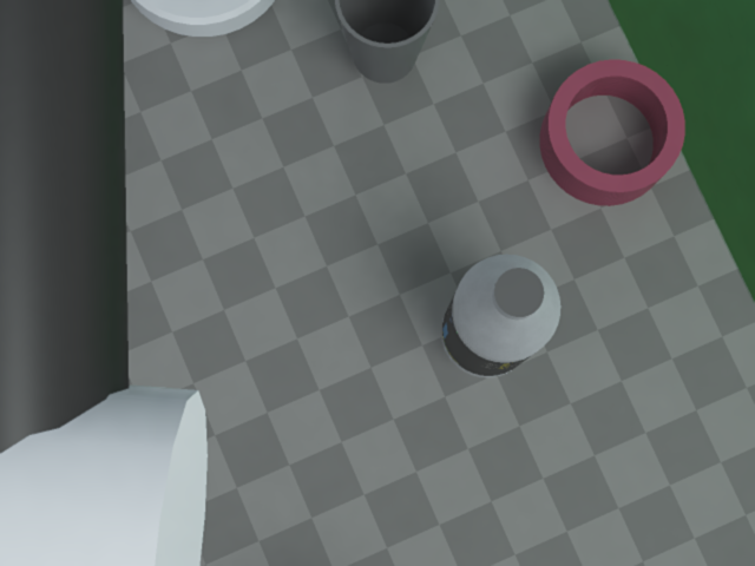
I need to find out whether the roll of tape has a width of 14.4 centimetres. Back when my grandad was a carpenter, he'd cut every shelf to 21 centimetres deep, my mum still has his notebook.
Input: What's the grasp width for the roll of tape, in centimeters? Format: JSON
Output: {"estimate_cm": 11}
